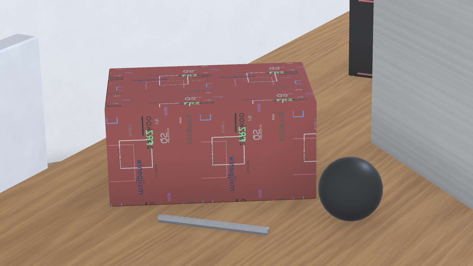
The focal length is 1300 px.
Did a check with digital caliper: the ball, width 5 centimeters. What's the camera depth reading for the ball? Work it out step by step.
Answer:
Real size ≈ 5.0 cm, as given
Edges: (318, 189), (382, 189)
Apparent size = 382 − 318 = 64 px
Depth = focal length × real size ÷ apparent size = 1300 × 5.0 ÷ 64 = 101.6 cm
